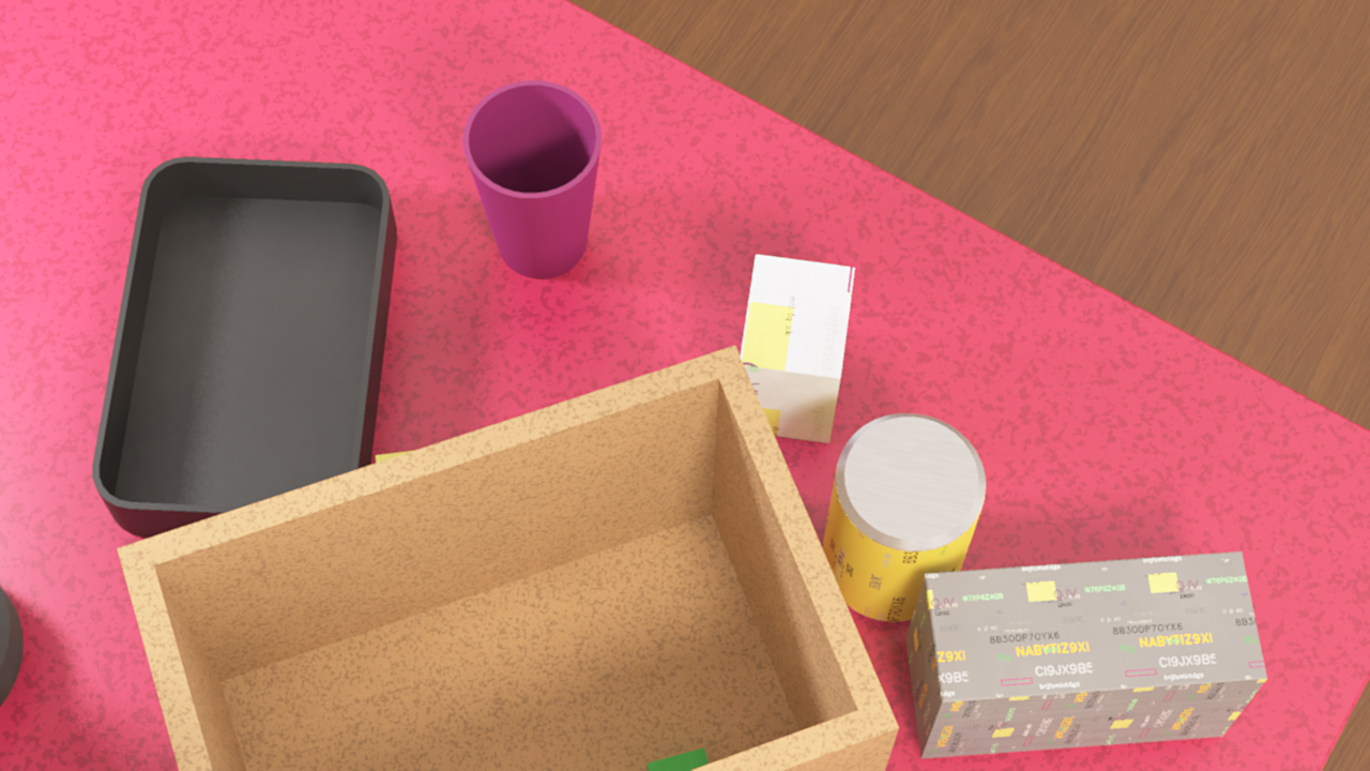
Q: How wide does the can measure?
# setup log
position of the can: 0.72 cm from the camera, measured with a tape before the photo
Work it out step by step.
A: 0.72 cm can't be right, so I'll go by the picture.
Distance from the camera ≈ 107.8 cm
Edge pixels: (831, 494), (970, 540)
Size in the image = √((970 − 831)² + (540 − 494)²) = 146 px
Focal length ≈ 2200 px
Real size = distance from the camera × size in the image ÷ focal length = 107.8 × 146 ÷ 2200 = 7.2 cm
